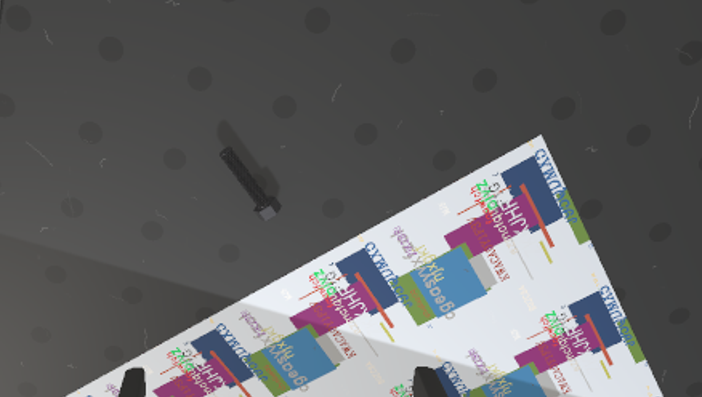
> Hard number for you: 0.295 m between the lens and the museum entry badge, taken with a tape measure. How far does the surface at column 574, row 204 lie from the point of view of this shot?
0.291 m
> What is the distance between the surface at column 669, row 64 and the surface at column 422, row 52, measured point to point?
0.095 m
